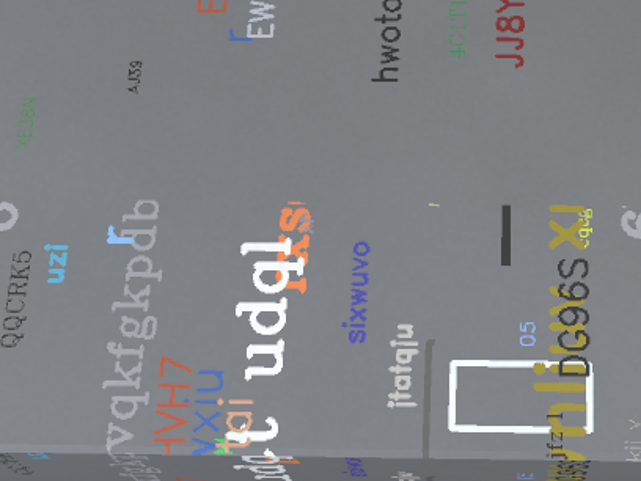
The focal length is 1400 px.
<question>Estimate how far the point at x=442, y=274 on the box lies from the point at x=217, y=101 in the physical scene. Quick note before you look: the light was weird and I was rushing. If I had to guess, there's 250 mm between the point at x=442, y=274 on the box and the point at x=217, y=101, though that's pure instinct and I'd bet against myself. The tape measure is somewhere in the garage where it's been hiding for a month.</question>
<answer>38 mm</answer>
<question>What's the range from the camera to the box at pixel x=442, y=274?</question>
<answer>170 mm</answer>
